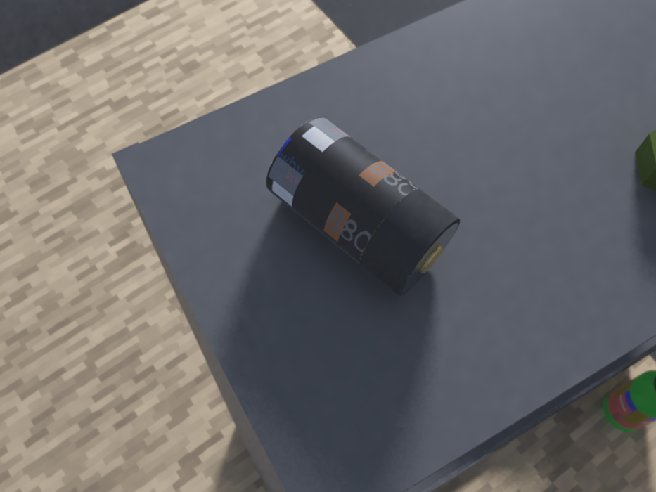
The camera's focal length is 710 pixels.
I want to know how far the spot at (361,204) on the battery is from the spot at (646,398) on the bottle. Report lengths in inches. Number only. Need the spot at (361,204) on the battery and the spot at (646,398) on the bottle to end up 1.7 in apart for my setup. 22.7
